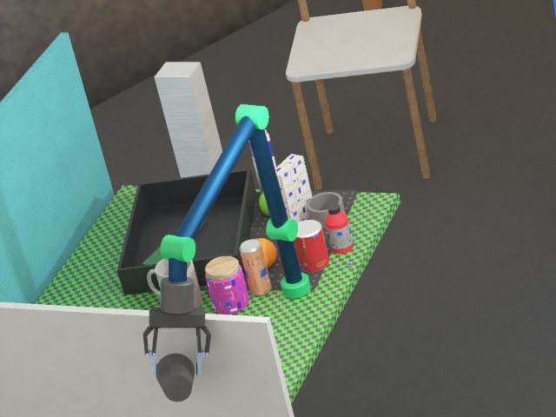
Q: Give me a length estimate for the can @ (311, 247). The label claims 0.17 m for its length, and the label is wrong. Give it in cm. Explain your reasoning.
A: Depth ≈ 487.8 cm
Opposite edges: (305, 221), (316, 271)
Apparent size = √((316 − 305)² + (271 − 221)²) = 51 px
Focal length ≈ 2030 px
True size = depth × apparent size / focal length = 487.8 × 51 / 2030 = 12.3 cm
